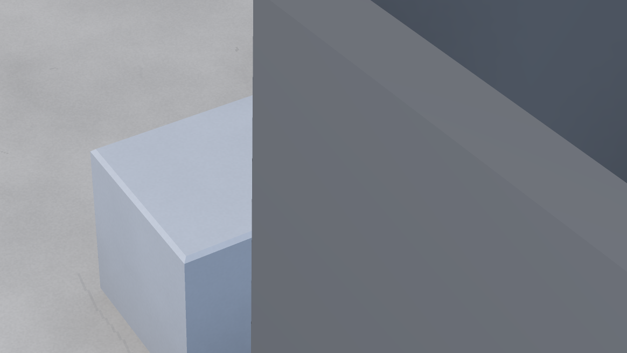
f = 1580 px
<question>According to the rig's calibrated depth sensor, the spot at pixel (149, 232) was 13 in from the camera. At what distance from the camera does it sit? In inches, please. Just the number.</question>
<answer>13</answer>
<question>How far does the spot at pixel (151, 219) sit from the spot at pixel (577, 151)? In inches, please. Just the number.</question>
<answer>6.2</answer>
